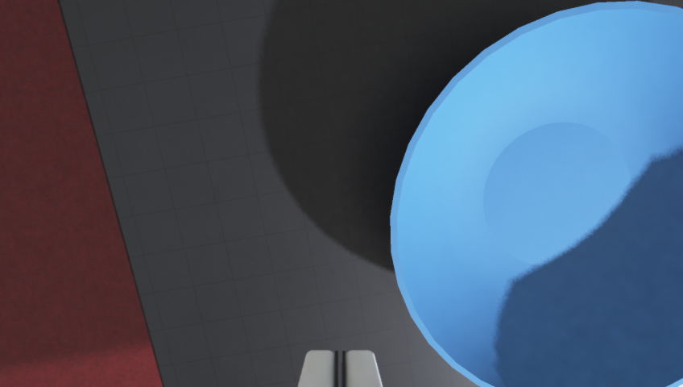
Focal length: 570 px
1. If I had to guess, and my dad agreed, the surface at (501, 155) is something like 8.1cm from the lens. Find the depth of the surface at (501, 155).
29.3cm
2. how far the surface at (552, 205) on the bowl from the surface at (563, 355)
7.8cm
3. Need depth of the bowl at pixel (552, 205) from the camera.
30cm
